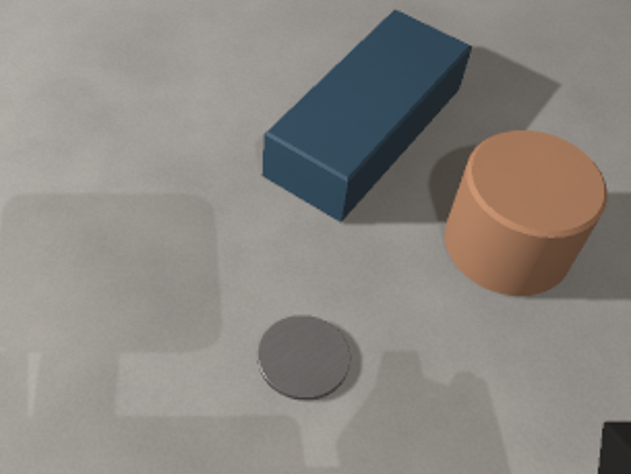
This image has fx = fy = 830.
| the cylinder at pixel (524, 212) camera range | 20 centimetres |
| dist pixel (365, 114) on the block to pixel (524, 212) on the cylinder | 5 centimetres |
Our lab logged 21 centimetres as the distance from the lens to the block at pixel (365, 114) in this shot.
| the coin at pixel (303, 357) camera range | 18 centimetres |
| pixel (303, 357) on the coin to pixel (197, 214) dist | 5 centimetres |
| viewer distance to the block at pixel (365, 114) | 21 centimetres |
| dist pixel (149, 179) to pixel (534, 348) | 10 centimetres |
